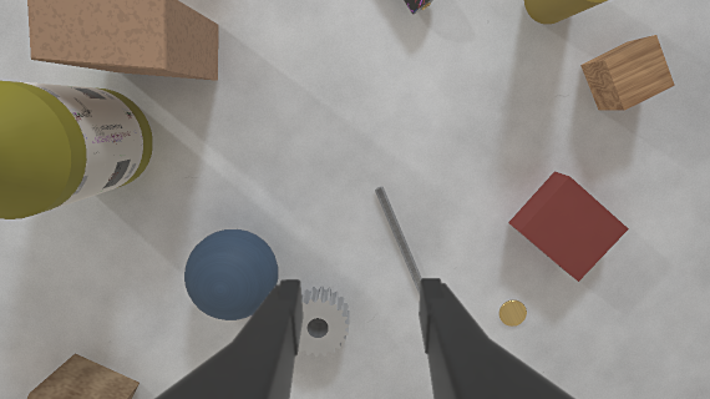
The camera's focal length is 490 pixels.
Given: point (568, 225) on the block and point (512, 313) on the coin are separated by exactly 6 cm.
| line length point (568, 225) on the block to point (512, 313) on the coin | 6 cm. |
